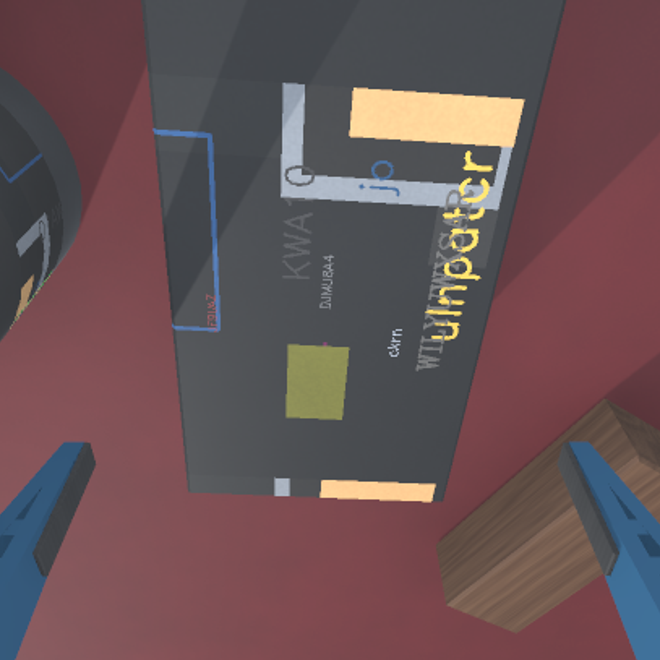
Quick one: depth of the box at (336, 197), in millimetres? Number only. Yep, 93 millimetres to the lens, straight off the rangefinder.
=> 93
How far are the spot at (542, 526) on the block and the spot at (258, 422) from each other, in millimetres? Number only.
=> 94
